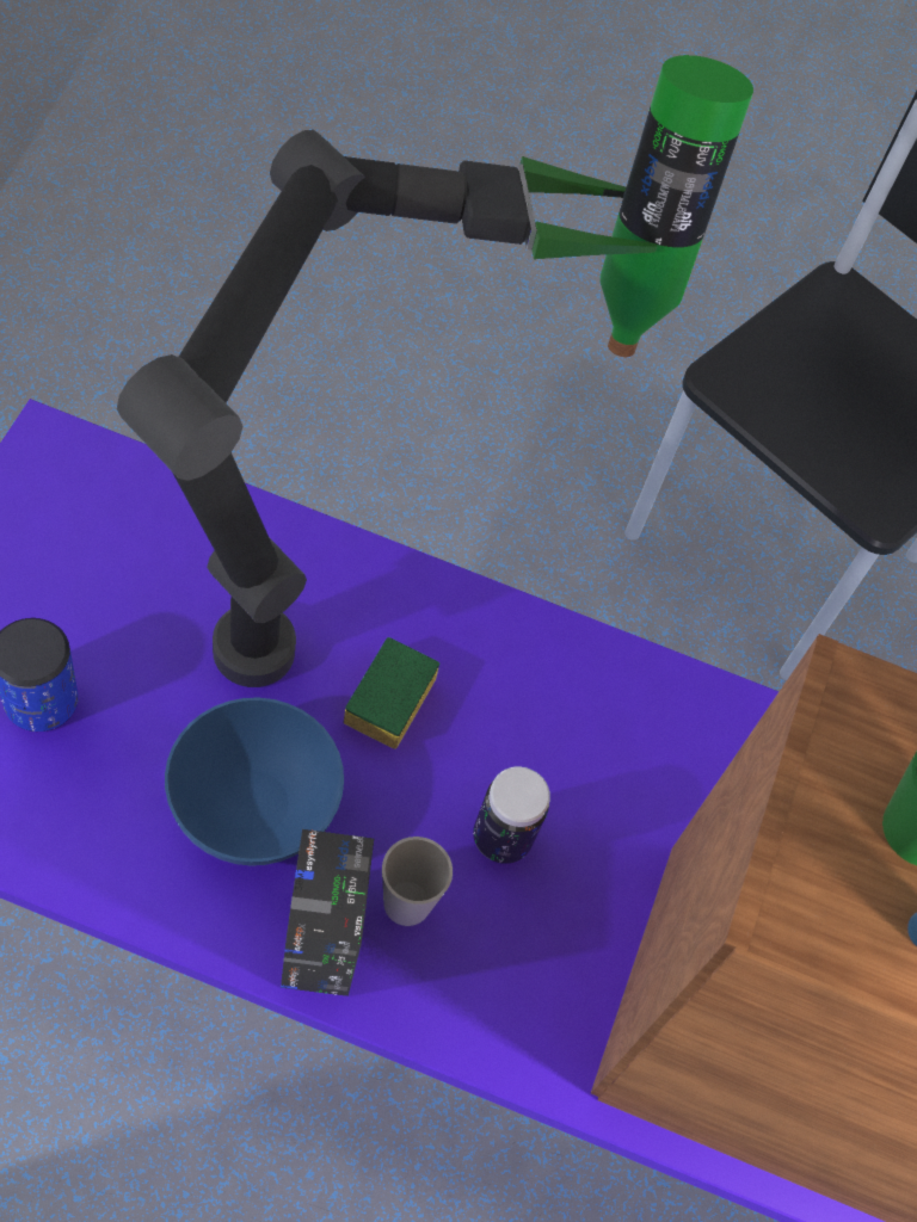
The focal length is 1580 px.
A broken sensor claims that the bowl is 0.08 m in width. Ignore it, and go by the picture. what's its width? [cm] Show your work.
Distance from the camera ≈ 153.5 cm
Edges: (165, 781), (343, 781)
Span in the image = 343 − 165 = 178 px
Real span = distance from the camera × span in the image / focal length = 153.5 × 178 / 1580 = 17.3 cm
